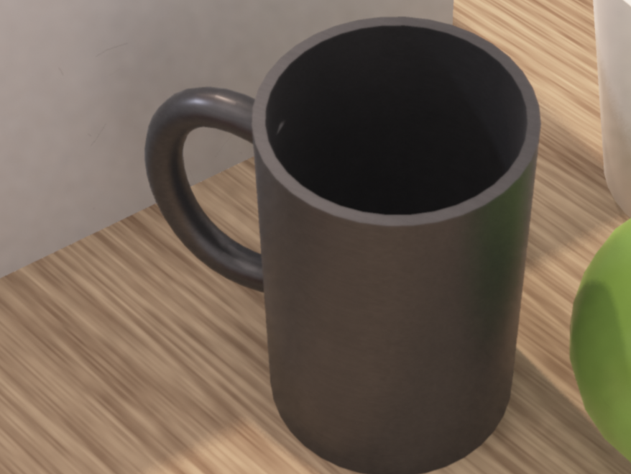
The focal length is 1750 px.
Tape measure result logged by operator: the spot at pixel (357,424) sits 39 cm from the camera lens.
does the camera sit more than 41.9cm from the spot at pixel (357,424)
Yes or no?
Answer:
no
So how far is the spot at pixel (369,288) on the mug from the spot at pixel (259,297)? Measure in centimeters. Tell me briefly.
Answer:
I get 9.1cm.
